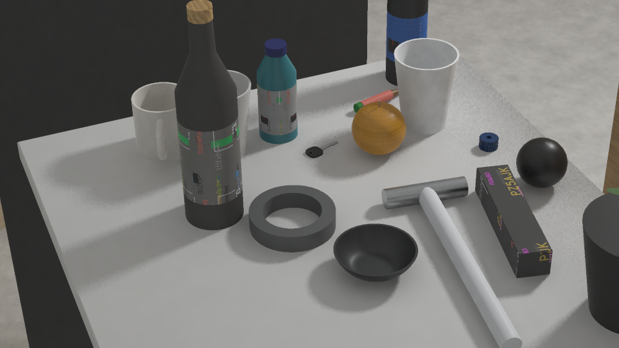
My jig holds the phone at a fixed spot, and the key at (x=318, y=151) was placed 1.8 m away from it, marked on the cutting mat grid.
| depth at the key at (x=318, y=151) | 1.8 m |
